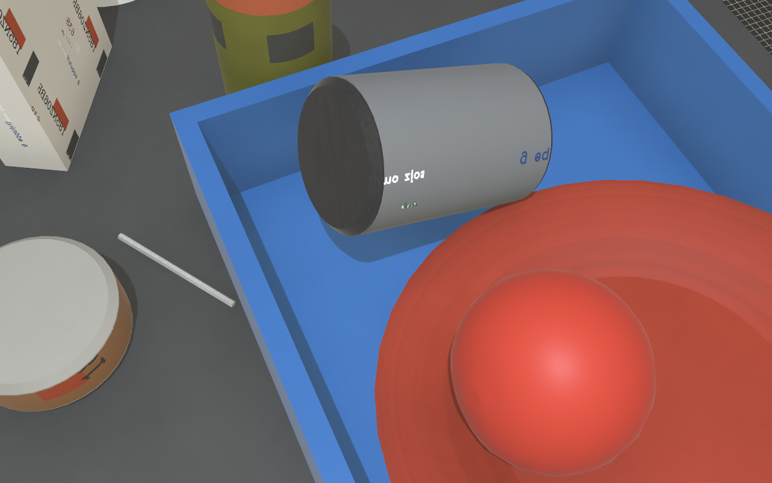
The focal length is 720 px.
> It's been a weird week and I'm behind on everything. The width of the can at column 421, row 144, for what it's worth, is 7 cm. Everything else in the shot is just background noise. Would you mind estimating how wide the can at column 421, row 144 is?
7 cm
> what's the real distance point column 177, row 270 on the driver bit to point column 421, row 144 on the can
approx. 16.7 cm
